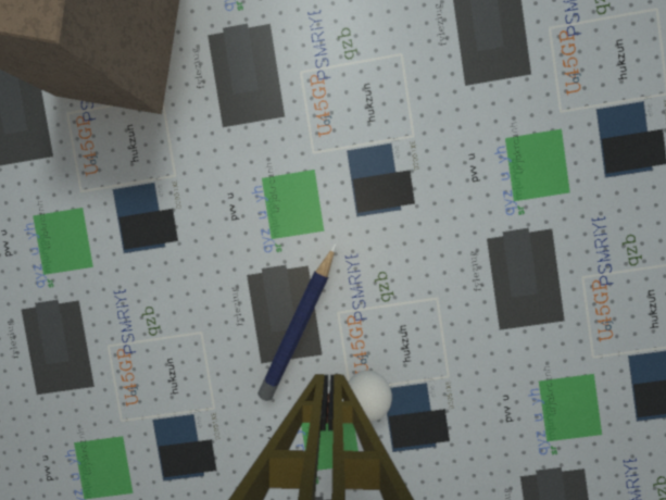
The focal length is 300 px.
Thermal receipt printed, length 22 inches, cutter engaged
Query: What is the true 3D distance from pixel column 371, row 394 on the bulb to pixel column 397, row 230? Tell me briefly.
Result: 3.9 inches or so.
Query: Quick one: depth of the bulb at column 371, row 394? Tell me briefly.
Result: 6.7 inches, roughly.
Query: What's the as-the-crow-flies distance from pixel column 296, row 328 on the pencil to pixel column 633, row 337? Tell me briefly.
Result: 8.5 inches or so.
